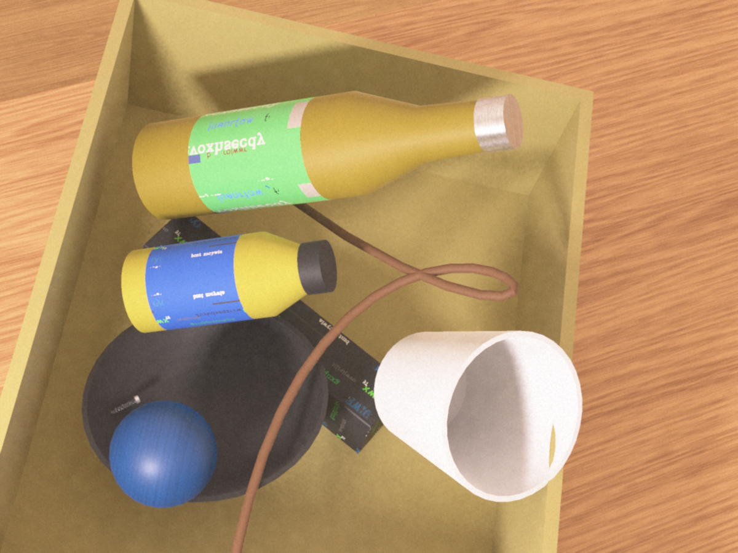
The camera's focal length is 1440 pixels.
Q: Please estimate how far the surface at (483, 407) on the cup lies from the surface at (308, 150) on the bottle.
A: 18 centimetres
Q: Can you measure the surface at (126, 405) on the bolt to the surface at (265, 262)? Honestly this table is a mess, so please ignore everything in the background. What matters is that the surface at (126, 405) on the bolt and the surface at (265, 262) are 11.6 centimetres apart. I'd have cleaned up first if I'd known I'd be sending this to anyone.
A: 11.6 centimetres
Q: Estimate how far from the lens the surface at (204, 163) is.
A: 79.1 centimetres
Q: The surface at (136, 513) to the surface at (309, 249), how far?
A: 18.1 centimetres
